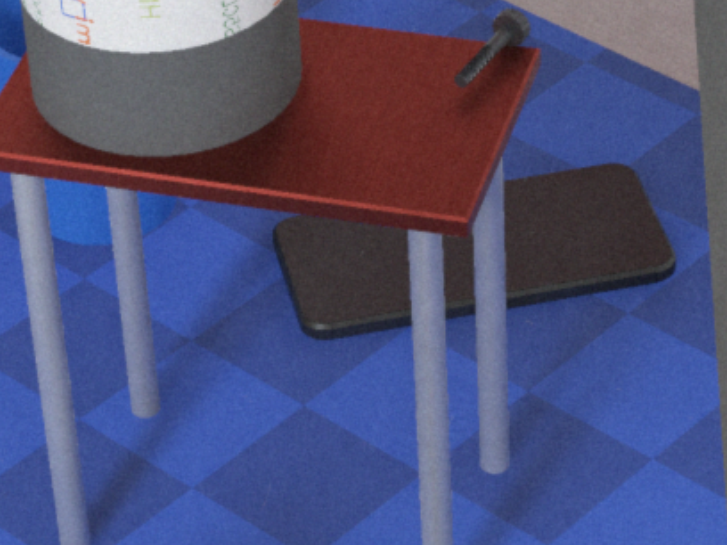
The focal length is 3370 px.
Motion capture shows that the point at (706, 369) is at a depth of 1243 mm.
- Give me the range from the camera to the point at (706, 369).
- 1243 mm
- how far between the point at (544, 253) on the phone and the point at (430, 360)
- 220 mm
